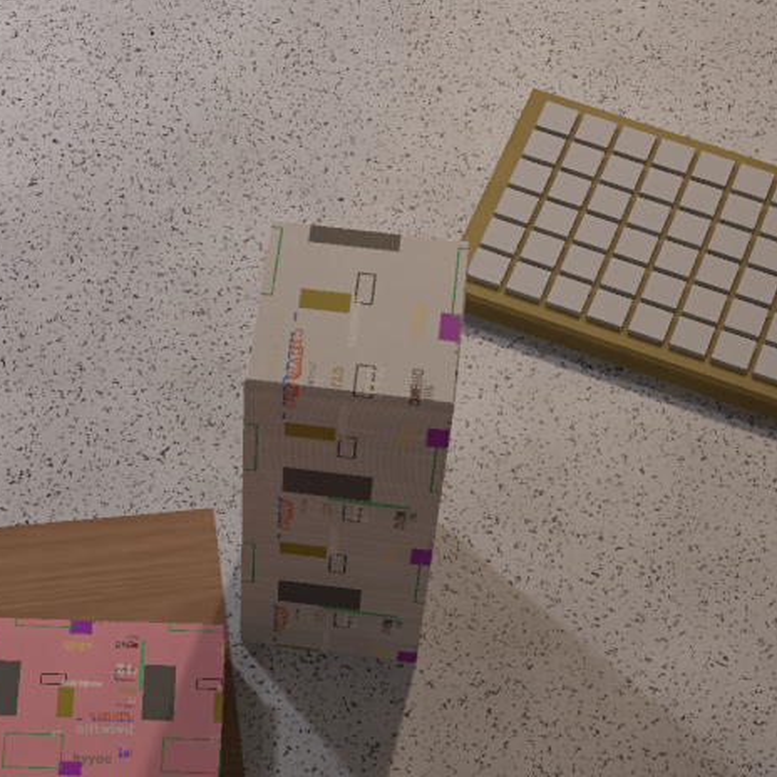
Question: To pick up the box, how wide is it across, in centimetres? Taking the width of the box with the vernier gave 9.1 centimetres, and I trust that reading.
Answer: 9.1 cm

